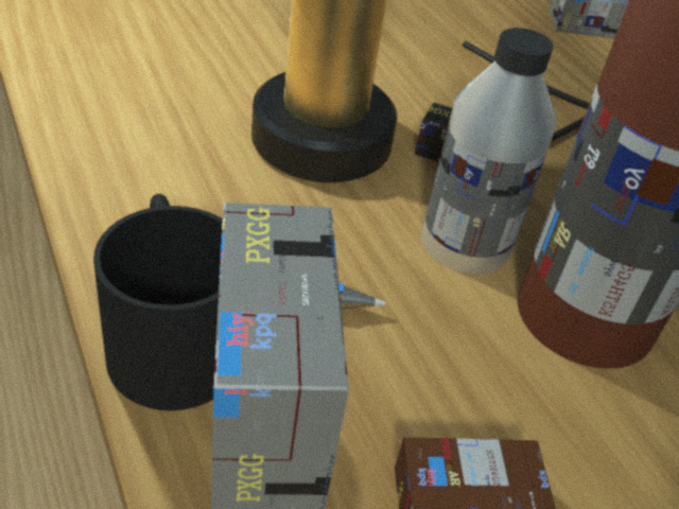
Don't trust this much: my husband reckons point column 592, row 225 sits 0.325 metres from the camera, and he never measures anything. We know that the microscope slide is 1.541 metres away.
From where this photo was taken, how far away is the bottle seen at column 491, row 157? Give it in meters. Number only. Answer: 0.473
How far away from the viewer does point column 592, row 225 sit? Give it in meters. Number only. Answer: 0.433
